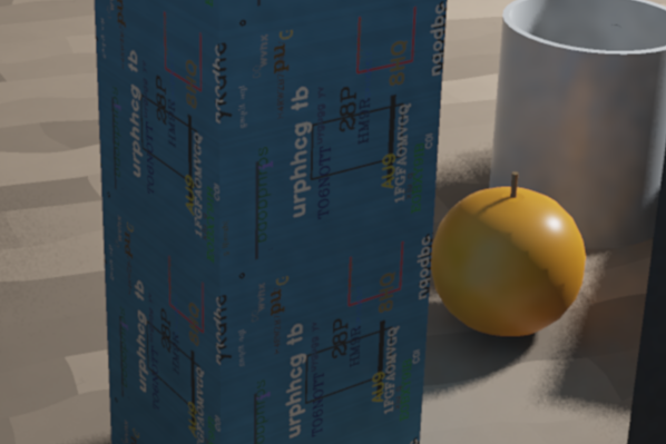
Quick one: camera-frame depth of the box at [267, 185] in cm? Around 43.8 cm.
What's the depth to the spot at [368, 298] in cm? The camera is 47.9 cm from the spot at [368, 298].
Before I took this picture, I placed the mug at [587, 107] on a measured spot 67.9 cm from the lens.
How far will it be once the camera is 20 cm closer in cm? Going by the figure you gave, it's 47.9 cm.
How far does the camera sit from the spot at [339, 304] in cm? 49.1 cm.
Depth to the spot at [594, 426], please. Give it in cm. 57.7 cm from the camera.
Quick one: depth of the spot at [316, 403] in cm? 50.3 cm from the camera.
